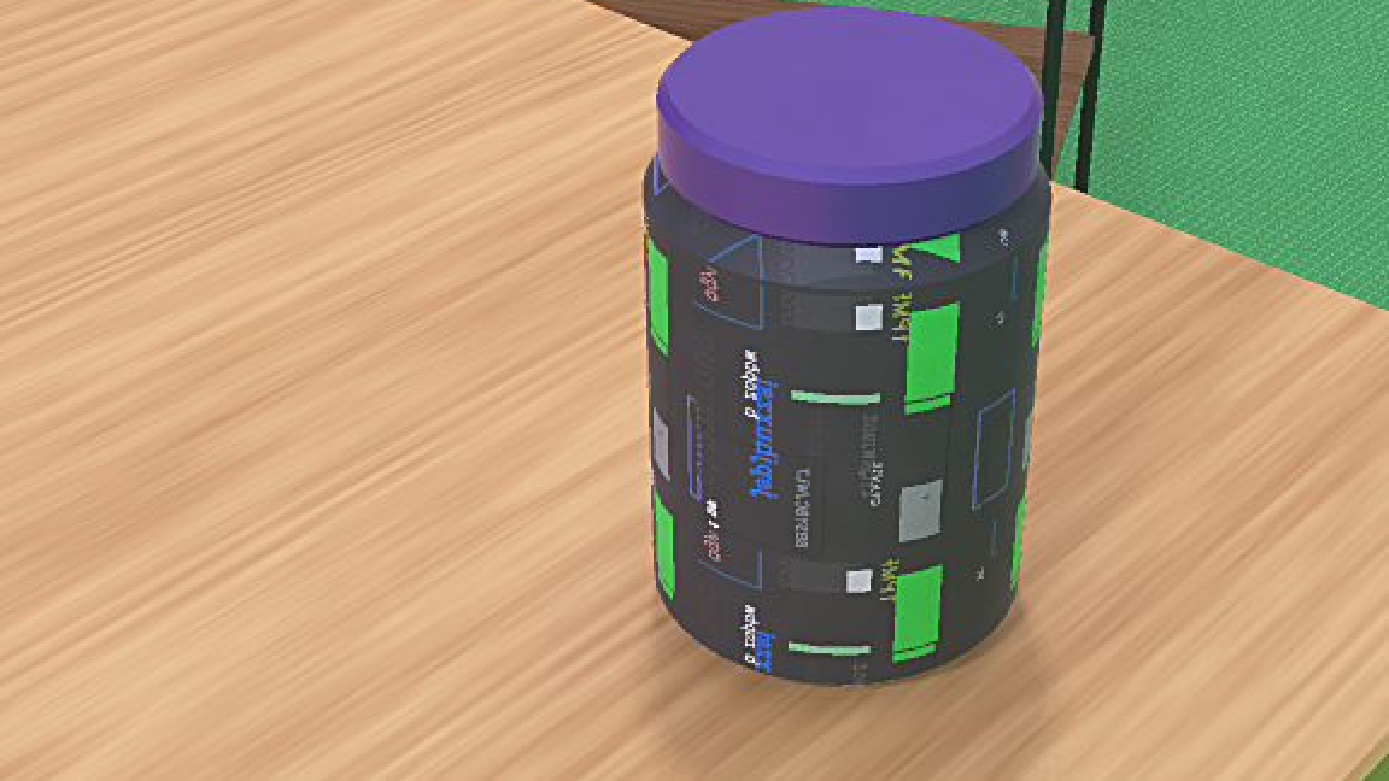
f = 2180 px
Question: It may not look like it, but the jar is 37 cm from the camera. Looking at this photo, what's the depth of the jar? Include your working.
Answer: Depth ≈ 37.0 cm (your figure)
No estimate is needed, so the answer is 37.0 cm.
